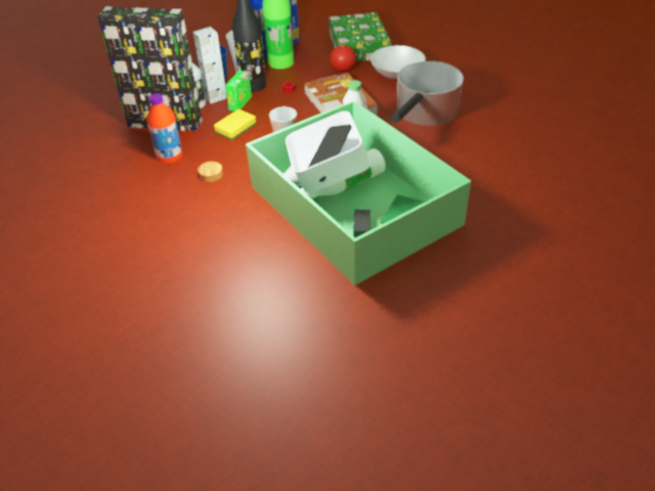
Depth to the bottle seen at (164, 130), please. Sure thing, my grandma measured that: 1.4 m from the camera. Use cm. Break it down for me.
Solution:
Distance from the camera ≈ 140.0 cm (as stated)
No estimate is needed, so the answer is 140.0 cm.
